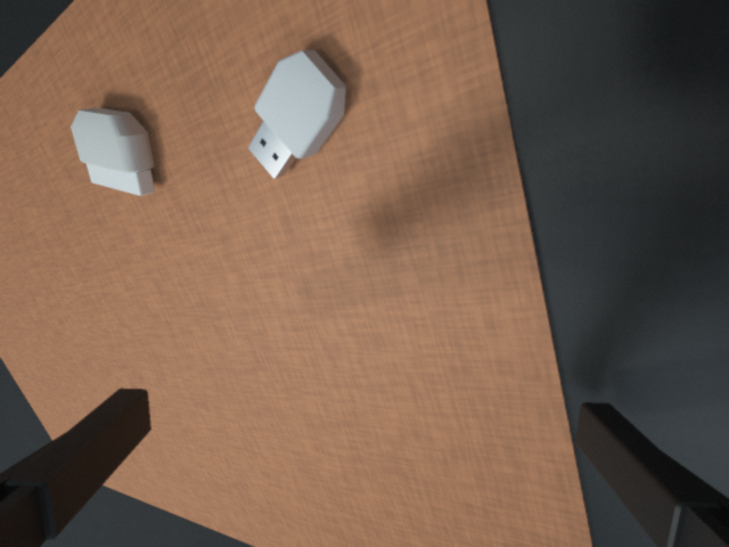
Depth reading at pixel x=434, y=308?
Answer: 12 cm
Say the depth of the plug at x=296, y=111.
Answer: 11 cm
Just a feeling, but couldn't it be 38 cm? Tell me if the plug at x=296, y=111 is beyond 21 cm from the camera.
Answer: No
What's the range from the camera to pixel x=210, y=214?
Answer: 15 cm
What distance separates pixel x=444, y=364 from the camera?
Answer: 13 cm
